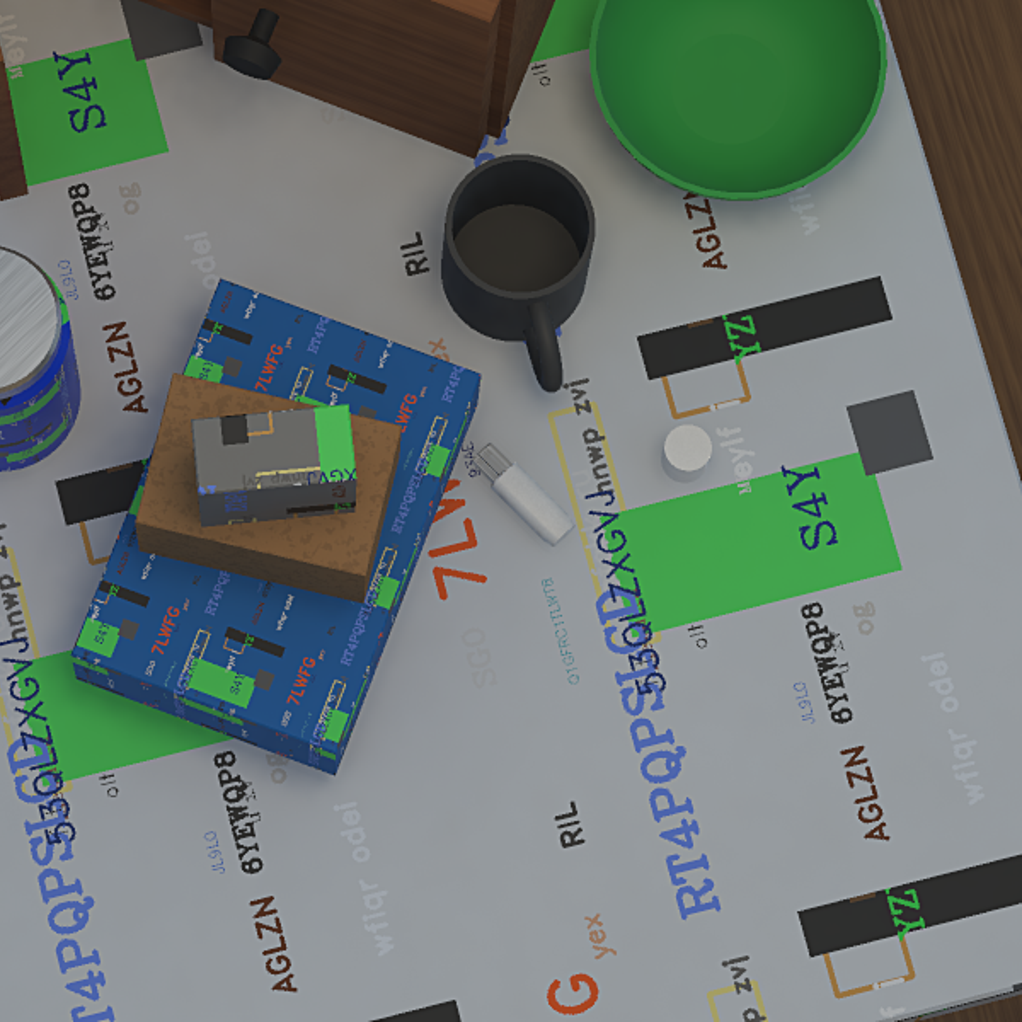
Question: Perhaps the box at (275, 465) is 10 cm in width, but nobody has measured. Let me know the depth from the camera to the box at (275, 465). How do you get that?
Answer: Physical size ≈ 6.9 cm
Opposite edges: (195, 473), (353, 458)
Size in the image = √((353 - 195)² + (473 - 458)²) = 159 px
Focal length ≈ 5210 px
Depth = focal length · physical size / size in the image = 5210 · 6.9 / 159 = 226.1 cm
